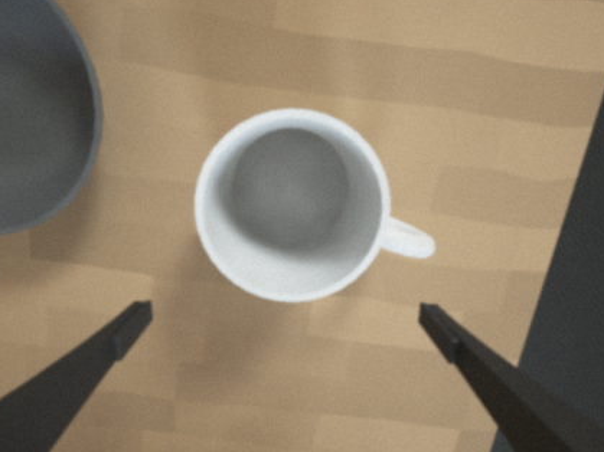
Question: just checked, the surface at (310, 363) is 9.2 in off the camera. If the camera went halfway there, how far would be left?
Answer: Going by the figure you gave, it's 4.6 in.

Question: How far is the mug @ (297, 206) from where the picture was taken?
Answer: 8.1 in.

